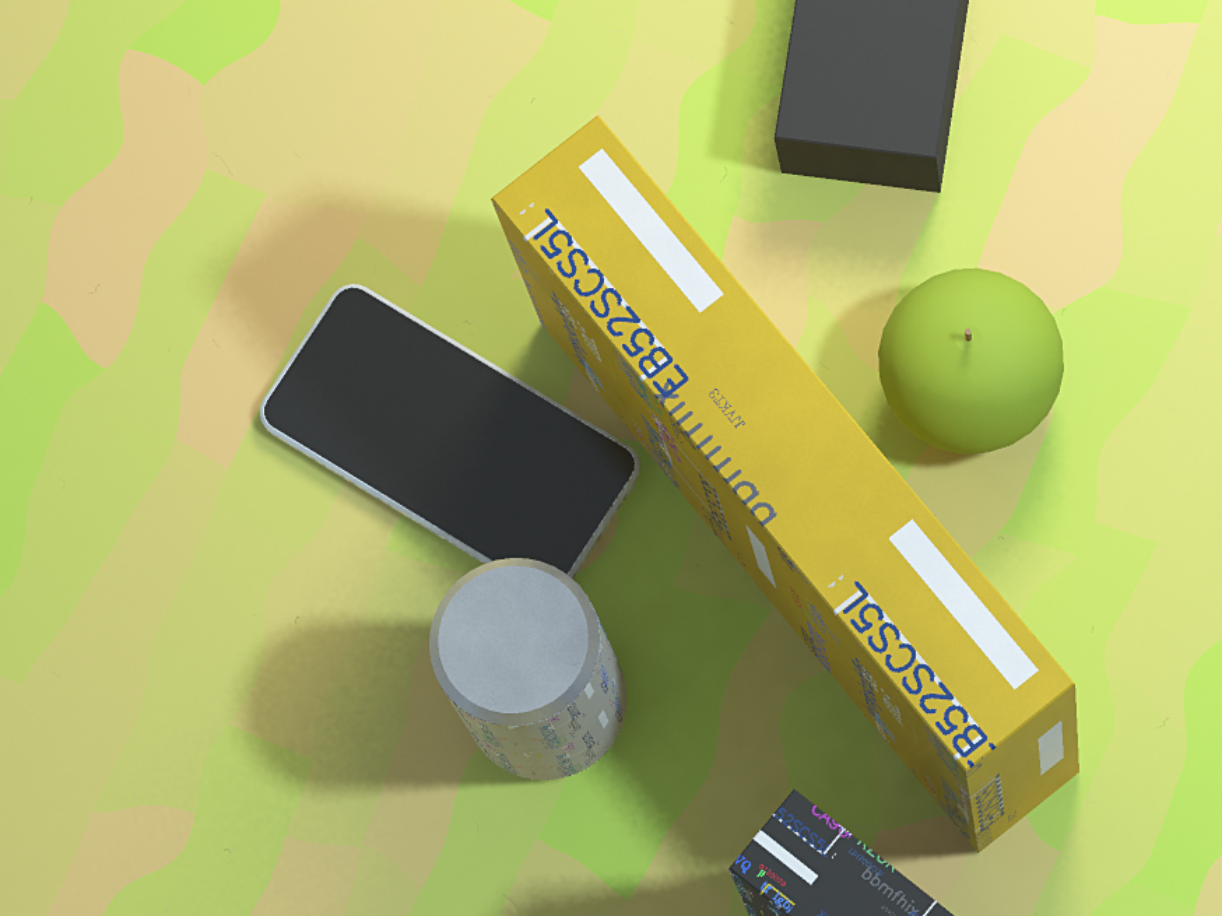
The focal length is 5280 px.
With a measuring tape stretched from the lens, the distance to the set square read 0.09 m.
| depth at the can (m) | 2.02 |
